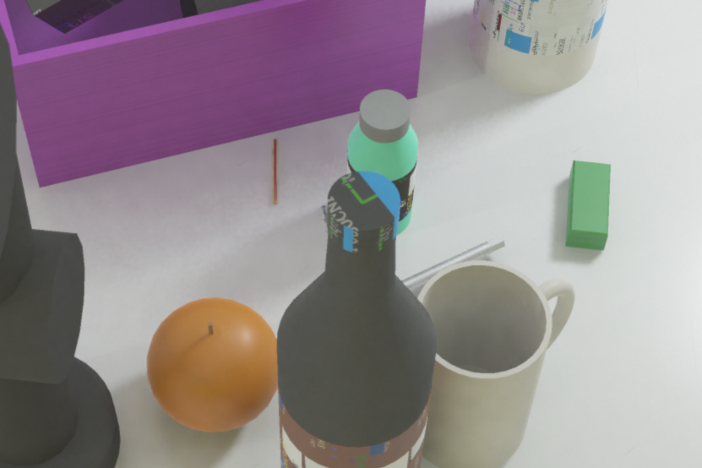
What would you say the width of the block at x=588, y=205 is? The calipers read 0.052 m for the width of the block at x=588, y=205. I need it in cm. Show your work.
Physical span ≈ 5.2 cm (given)
So the width is 5.2 cm.
